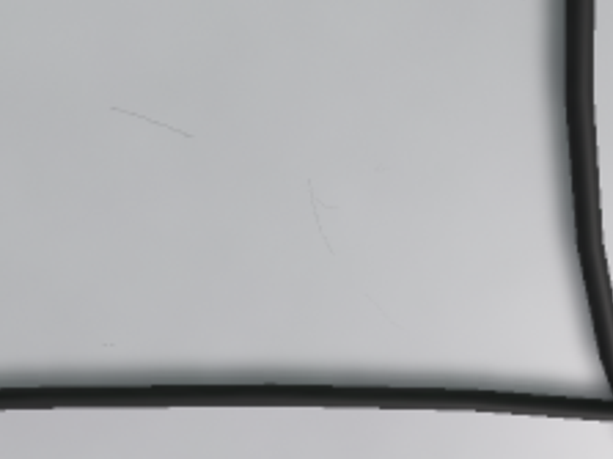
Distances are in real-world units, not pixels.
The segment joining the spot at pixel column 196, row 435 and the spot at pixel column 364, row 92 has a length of 10.2 centimeters.
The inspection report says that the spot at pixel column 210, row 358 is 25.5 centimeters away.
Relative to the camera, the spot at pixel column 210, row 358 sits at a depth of 25.5 centimeters.
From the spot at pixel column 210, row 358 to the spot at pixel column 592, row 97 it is 10.1 centimeters.
